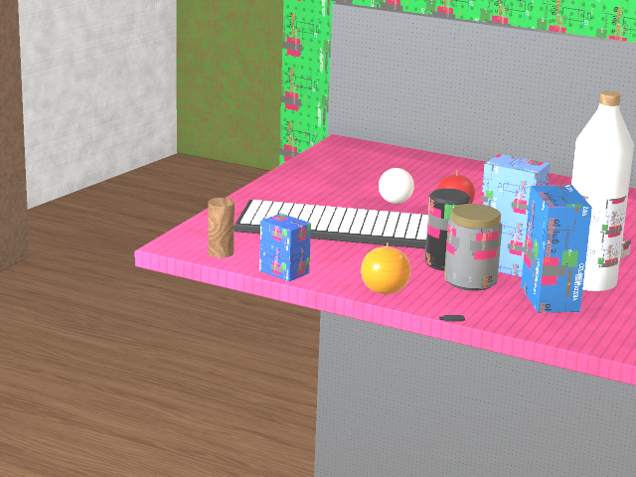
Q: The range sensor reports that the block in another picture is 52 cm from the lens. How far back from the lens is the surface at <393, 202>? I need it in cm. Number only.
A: 256
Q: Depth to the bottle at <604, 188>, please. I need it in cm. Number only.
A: 217
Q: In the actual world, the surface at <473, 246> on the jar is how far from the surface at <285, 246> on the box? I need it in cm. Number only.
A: 29
